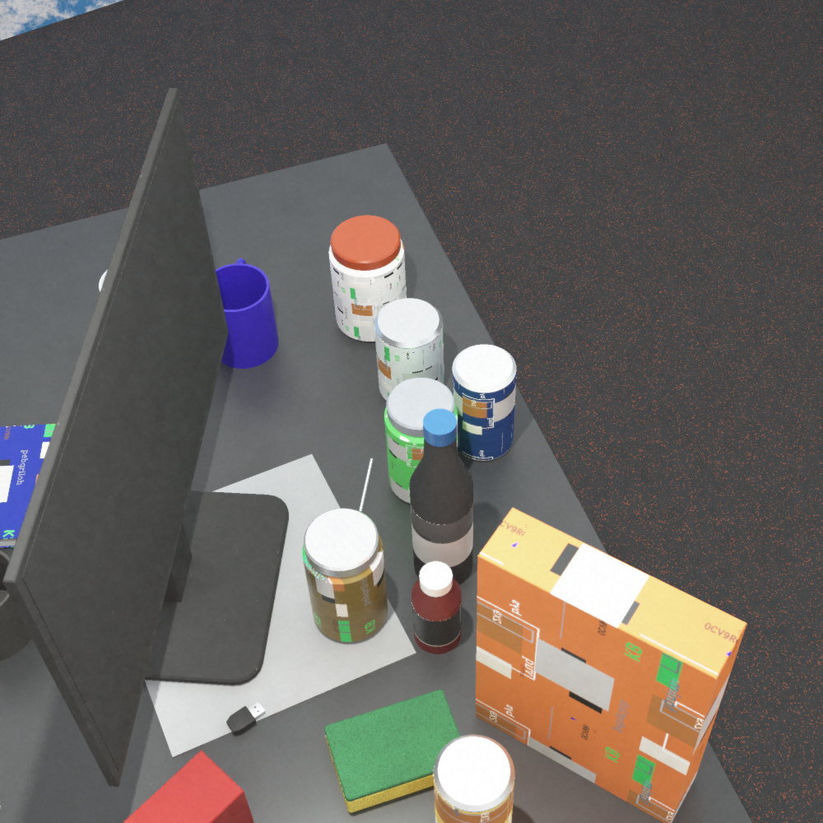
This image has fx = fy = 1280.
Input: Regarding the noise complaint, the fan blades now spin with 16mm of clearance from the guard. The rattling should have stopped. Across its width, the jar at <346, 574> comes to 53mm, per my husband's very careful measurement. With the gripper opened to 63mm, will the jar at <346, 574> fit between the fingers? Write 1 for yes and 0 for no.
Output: 1
